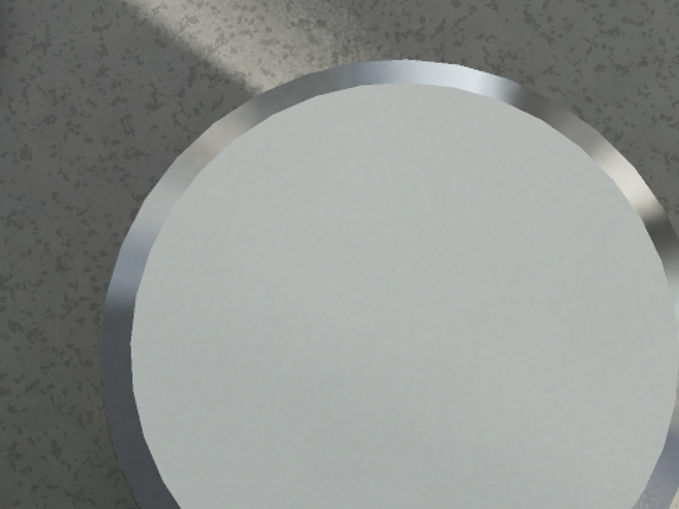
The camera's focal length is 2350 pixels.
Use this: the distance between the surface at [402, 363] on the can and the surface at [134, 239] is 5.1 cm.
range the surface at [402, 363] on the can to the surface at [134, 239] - 5.1 cm
